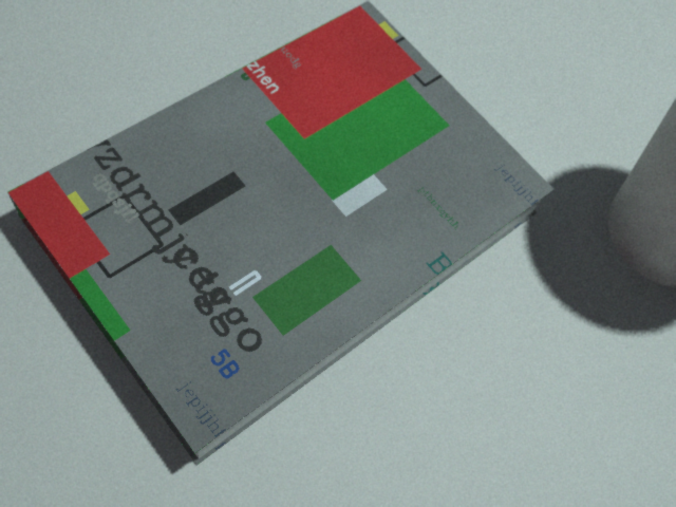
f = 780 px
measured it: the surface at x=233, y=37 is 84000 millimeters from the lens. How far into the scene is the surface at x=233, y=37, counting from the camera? I think there's been a mix-up: it looks like 408 millimeters, not 84000 millimeters.
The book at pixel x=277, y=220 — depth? 338 millimeters.
